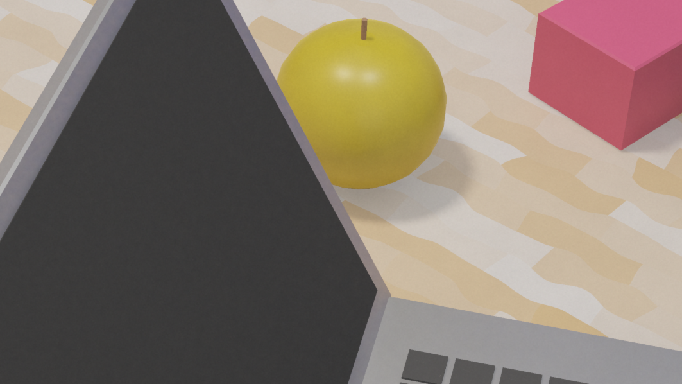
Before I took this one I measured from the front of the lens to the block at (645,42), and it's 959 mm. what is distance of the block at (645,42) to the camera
959 mm.
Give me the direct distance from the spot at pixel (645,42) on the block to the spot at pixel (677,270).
126 mm.
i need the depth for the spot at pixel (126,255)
667 mm.
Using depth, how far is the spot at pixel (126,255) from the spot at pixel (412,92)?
266 mm.
